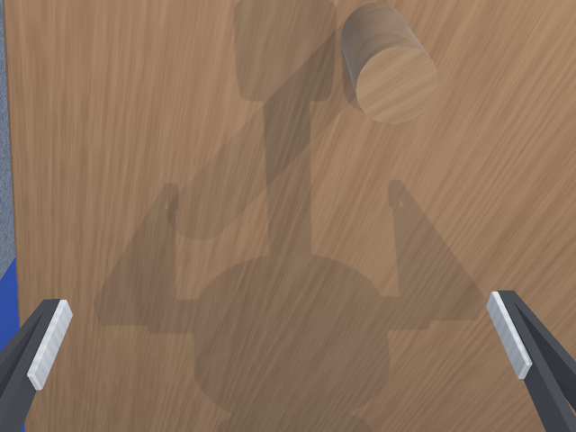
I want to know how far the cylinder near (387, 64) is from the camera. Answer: approx. 16.9 cm
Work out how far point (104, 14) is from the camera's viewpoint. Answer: approx. 21.2 cm
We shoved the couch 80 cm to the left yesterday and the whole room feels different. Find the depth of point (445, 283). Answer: approx. 31.3 cm
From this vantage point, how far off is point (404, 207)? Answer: approx. 27.6 cm
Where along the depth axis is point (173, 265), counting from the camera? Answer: approx. 30.2 cm
